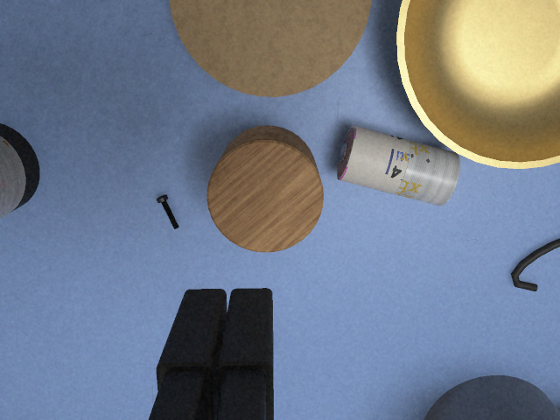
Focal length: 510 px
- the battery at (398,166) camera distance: 0.226 m
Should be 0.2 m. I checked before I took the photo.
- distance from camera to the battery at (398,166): 0.2 m
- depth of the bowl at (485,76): 0.209 m
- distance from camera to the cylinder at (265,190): 0.186 m
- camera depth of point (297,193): 0.186 m
